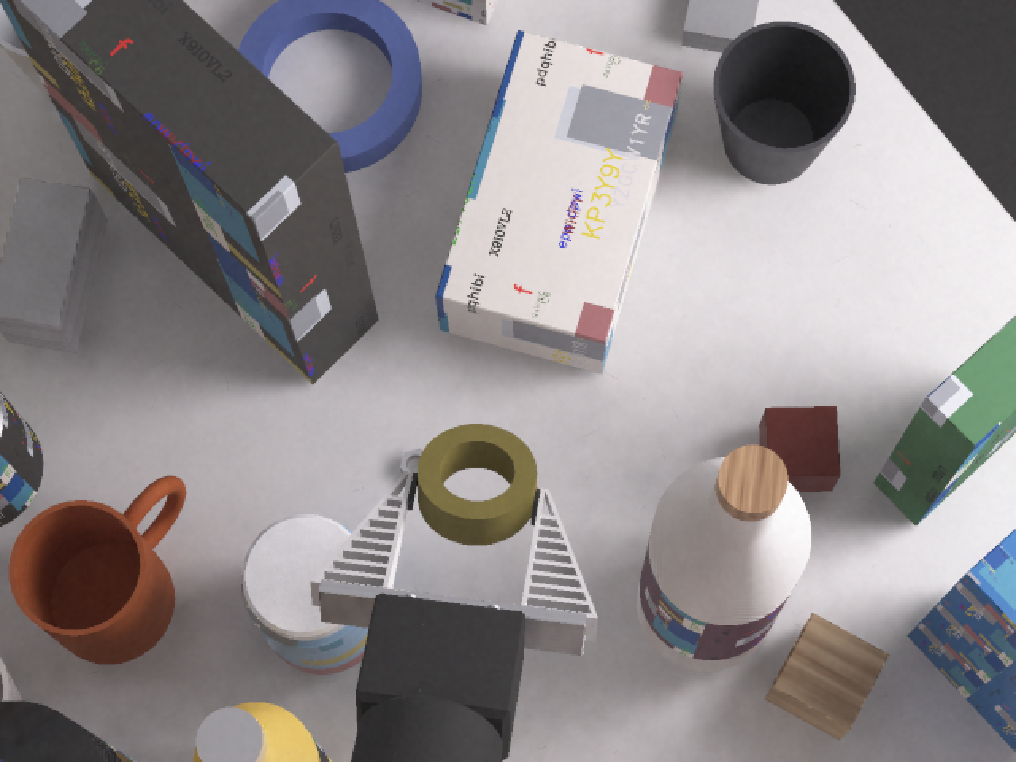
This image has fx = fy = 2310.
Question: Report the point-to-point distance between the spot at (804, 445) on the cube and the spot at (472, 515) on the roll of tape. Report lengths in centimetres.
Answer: 34.8 centimeters

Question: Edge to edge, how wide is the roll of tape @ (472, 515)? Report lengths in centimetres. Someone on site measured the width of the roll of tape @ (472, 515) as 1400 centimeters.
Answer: It looks closer to 5 centimeters, so I'd double-check that 1400 centimeters.

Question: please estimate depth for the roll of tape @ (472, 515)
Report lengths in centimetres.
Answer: 96.2 centimeters

